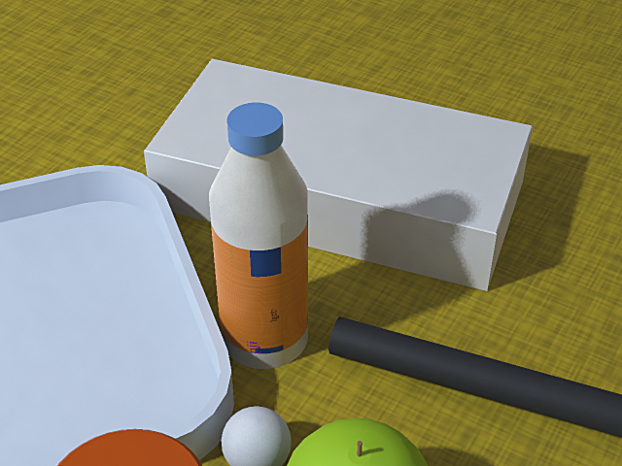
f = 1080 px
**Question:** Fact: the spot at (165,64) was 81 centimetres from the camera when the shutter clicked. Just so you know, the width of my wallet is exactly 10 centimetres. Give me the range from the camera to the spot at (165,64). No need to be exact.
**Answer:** 81 centimetres

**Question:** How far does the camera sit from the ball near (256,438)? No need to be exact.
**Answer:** 53 centimetres

